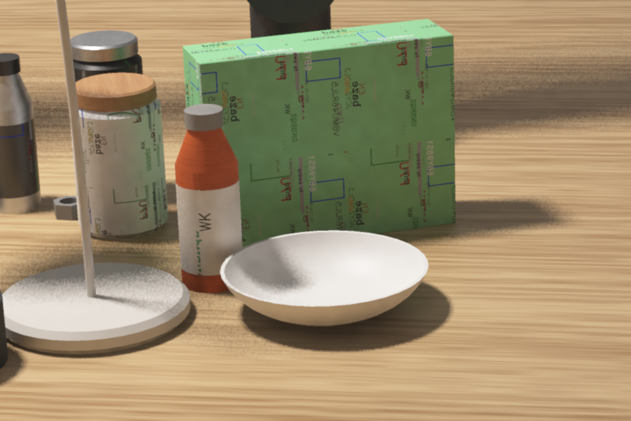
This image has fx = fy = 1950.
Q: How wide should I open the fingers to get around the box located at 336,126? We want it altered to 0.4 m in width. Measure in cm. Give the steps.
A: Distance ≈ 161.3 cm
Opposite edges: (230, 145), (454, 120)
Apparent size = √((454 − 230)² + (145 − 120)²) = 225 px
Actual size = distance × apparent size / focal length = 161.3 × 225 / 1950 = 18.6 cm
